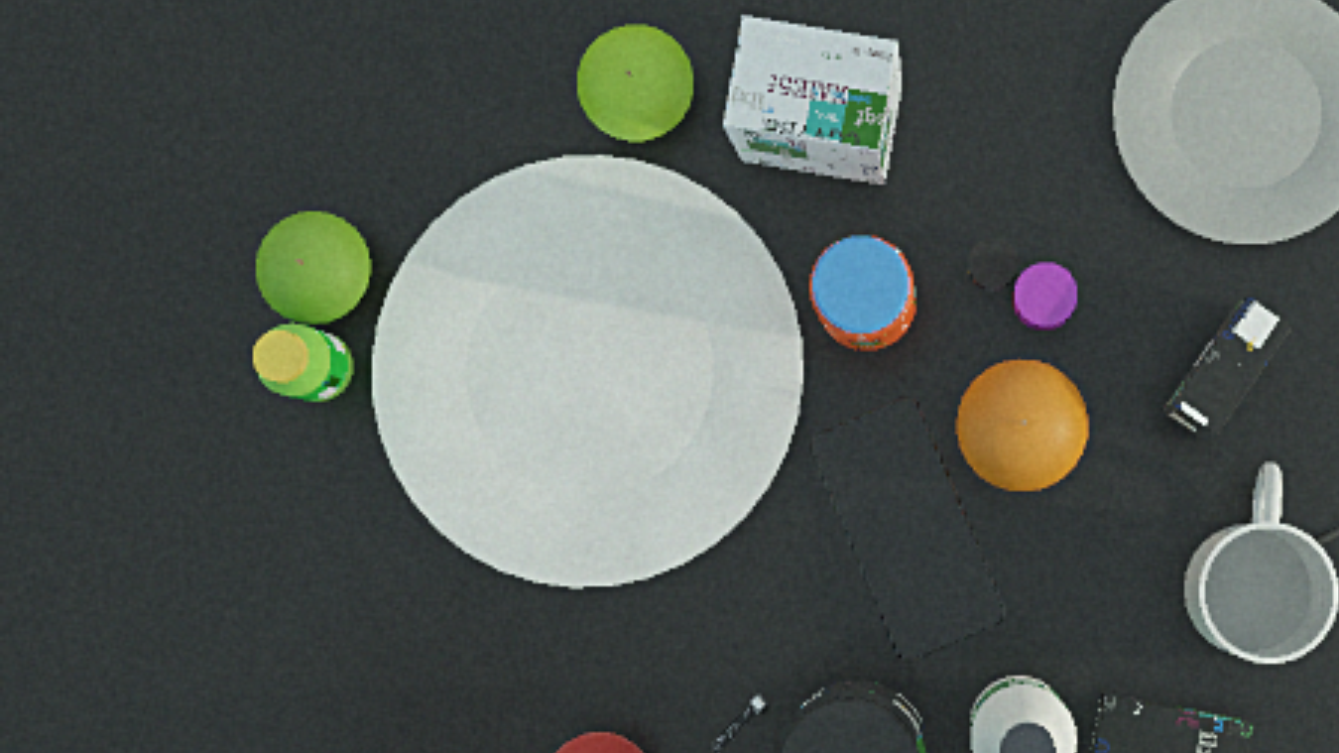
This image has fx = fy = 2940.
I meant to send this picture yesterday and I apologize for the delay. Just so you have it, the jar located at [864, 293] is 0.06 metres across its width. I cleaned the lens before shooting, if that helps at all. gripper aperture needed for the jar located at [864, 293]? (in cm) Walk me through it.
Actual span = 6.0 cm, as given
So the width is 6.0 cm.
